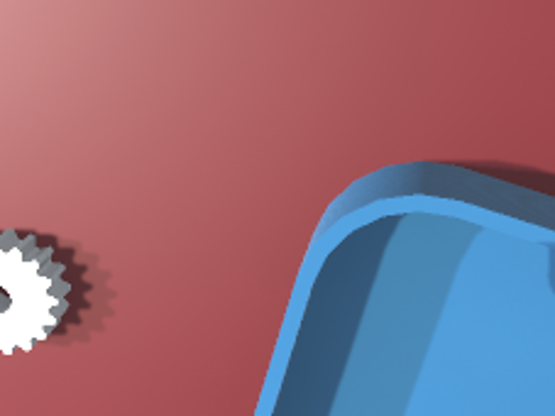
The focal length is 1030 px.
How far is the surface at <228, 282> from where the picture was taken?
273 millimetres
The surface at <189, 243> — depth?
272 millimetres
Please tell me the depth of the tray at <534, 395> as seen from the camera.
266 millimetres
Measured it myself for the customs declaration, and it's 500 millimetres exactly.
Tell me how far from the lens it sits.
500 millimetres
